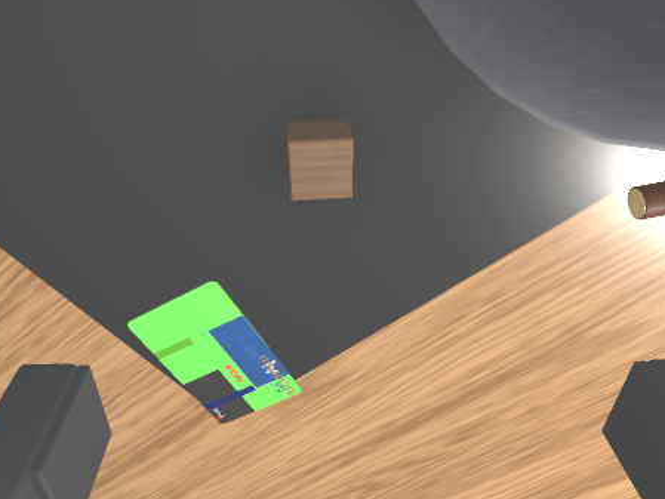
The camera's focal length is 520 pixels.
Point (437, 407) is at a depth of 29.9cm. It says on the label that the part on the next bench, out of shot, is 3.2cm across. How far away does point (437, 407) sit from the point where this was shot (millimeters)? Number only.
299

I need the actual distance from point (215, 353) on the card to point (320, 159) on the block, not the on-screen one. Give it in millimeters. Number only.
128

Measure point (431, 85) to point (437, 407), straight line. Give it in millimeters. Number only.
181

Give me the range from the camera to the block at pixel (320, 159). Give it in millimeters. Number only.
190

